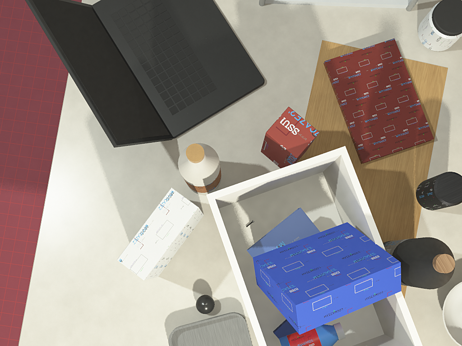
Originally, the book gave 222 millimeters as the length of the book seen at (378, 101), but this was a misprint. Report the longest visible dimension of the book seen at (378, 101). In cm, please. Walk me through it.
Distance ~ 127.7 cm
Edges: (359, 49), (397, 151)
Size in the image = sqrt((397 - 359)**2 + (151 - 49)**2) = 109 px
Focal length ~ 600 px
True size = distance * size in the image / focal length = 127.7 * 109 / 600 = 23.2 cm
